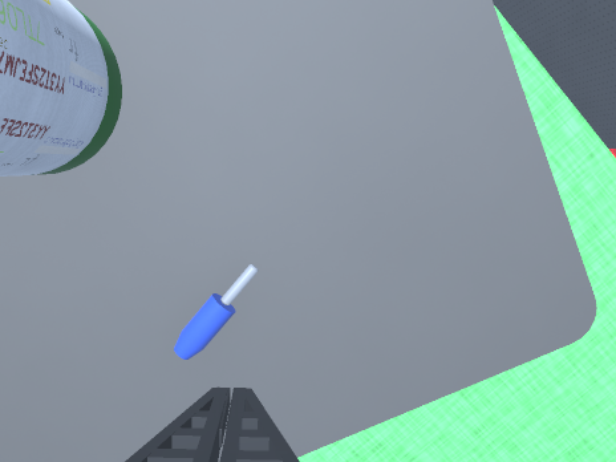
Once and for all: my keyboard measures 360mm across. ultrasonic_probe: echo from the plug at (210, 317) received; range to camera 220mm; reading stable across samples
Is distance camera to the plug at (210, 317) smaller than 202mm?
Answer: No
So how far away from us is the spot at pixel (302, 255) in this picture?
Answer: 233mm
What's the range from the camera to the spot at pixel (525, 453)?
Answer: 257mm
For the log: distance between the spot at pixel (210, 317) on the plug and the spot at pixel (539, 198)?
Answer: 165mm
